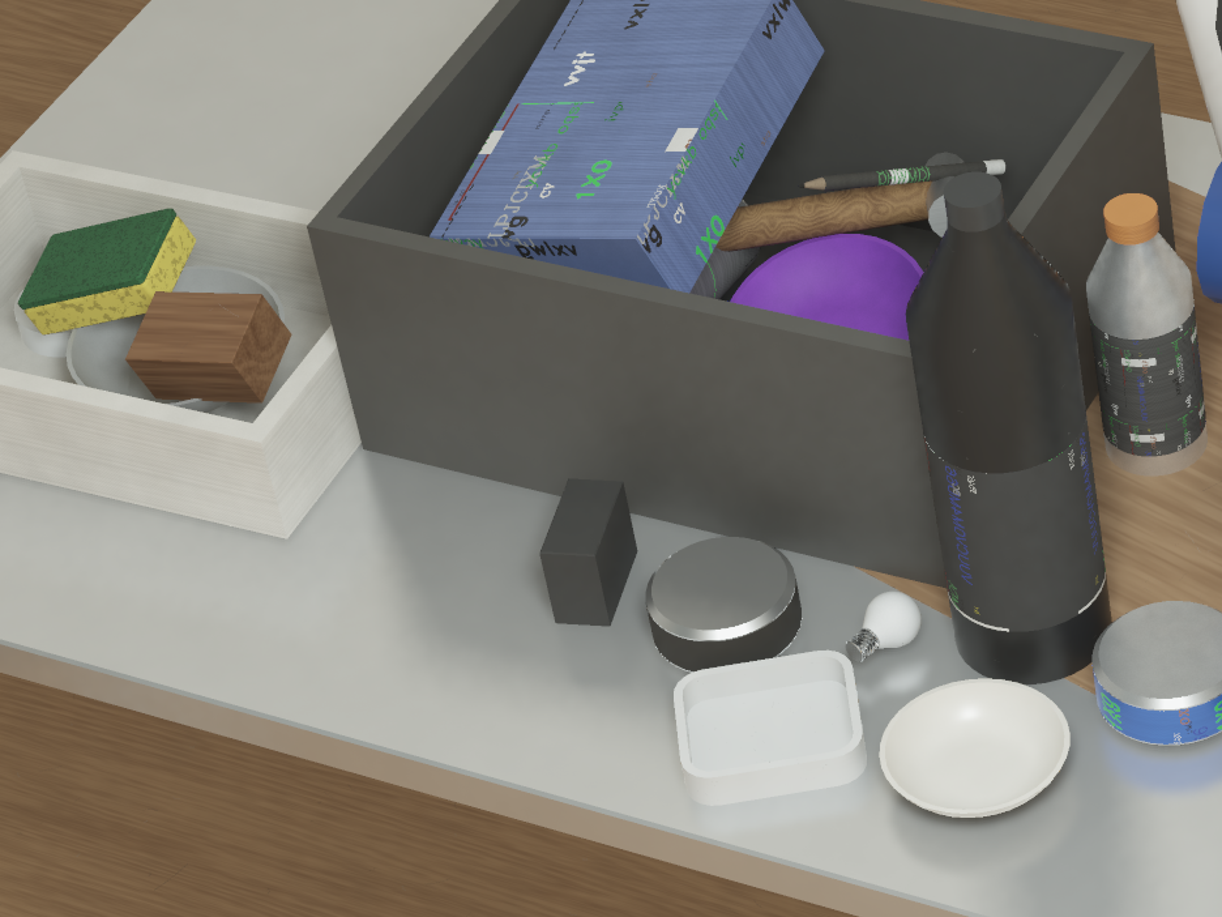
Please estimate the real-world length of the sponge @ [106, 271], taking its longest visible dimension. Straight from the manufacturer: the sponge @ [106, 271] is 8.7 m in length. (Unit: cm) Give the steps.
8.7 m can't be right, so I'll go by the picture.
Depth ≈ 295.4 cm
Endpoints: (23, 291), (189, 253)
Span in pixels = √((189 − 23)² + (291 − 253)²) = 170 px
Focal length ≈ 4870 px
True span = depth × span in pixels / focal length = 295.4 × 170 / 4870 = 10.3 cm
